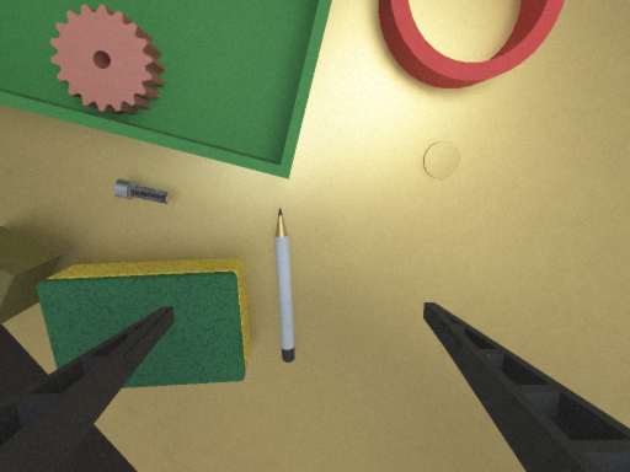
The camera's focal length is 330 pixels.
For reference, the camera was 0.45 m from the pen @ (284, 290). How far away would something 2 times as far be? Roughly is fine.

0.9 m

